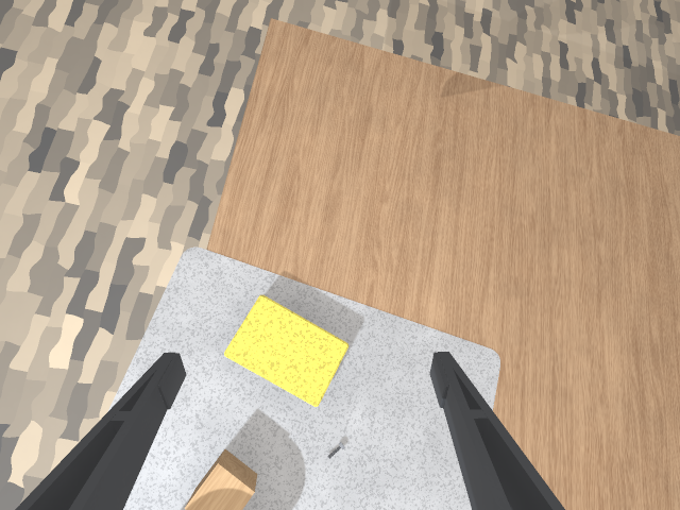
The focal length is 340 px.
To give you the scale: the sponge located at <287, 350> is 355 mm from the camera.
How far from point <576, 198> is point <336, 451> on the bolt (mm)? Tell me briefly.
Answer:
484 mm
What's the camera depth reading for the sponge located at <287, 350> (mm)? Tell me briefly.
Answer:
The stated value is 355 mm.
